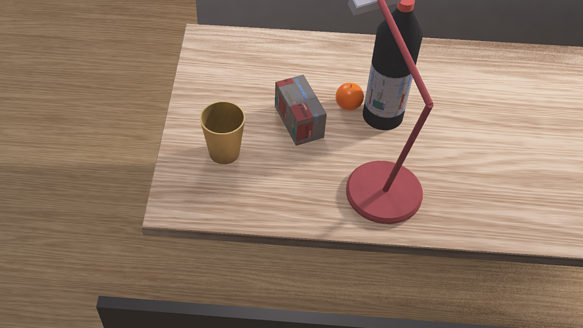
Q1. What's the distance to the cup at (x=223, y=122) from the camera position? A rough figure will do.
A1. Maybe 58 inches.

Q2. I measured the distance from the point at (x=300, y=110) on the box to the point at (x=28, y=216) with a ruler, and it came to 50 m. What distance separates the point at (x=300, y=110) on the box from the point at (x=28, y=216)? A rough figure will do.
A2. About 50 inches, going by the photo. Is 50 m a typo?

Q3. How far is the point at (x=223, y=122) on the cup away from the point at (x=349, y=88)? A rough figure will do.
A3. Roughly 11 inches in a straight line.

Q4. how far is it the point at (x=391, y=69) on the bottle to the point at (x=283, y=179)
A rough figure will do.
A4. I'd say 12 inches.

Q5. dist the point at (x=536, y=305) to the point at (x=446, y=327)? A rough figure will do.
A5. About 48 inches apart.

